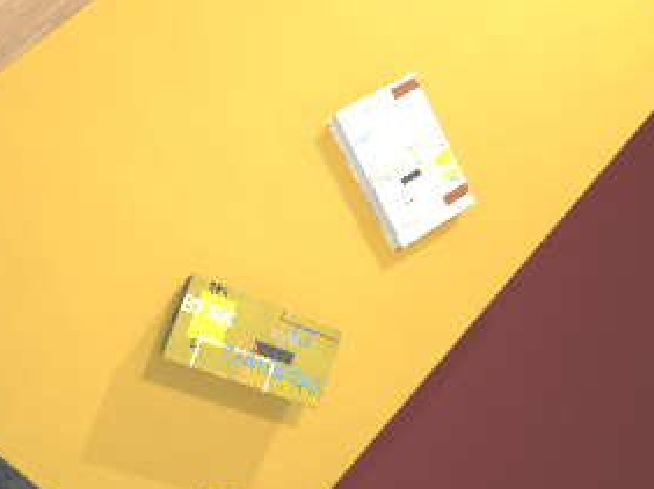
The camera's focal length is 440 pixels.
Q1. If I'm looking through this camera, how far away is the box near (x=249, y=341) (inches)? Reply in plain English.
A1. Looks like 16.3in.

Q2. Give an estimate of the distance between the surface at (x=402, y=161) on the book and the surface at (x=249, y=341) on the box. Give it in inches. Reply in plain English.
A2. About 11.6in.

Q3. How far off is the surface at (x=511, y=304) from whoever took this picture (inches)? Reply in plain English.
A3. It's about 59.5in away.

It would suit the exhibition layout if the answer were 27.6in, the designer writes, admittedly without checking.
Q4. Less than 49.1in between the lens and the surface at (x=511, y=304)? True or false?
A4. False

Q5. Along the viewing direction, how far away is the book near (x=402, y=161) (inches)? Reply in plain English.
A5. The book near (x=402, y=161) sits about 22.5in away.

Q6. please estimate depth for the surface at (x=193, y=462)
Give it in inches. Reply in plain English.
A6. Estimated at 17.4in.

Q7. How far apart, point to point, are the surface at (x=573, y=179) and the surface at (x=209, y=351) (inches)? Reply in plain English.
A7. Estimated: 22.9in.

